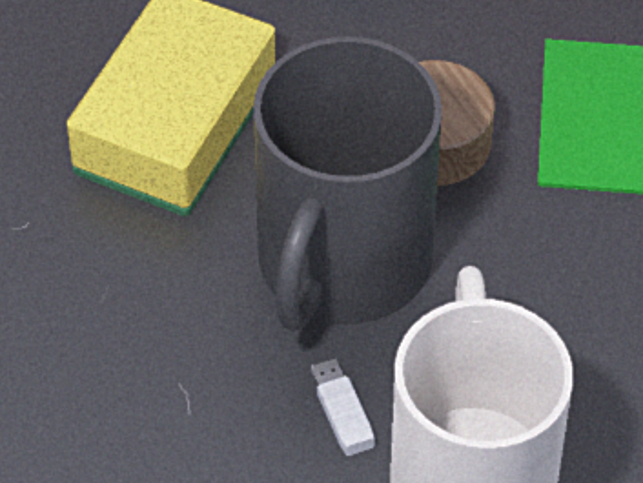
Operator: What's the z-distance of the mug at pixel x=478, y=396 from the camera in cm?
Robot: 109.9
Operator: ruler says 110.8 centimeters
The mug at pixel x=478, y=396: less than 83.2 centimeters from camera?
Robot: No.
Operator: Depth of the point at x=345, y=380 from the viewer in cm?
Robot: 111.9
